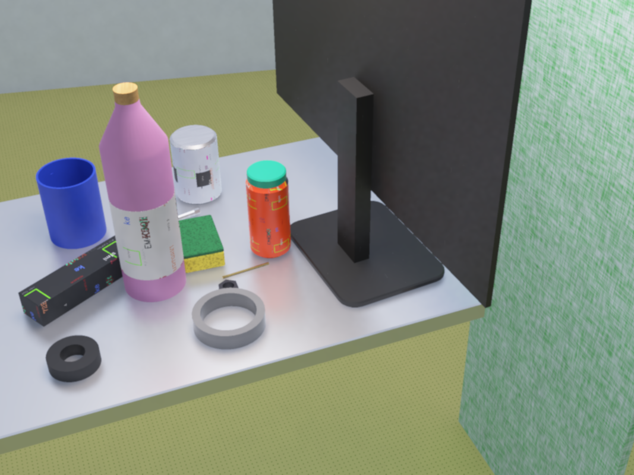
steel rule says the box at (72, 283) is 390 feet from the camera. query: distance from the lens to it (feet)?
That 390 feet doesn't fit this picture. I'd estimate 4 feet.

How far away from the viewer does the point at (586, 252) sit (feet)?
5.1 feet from the camera.

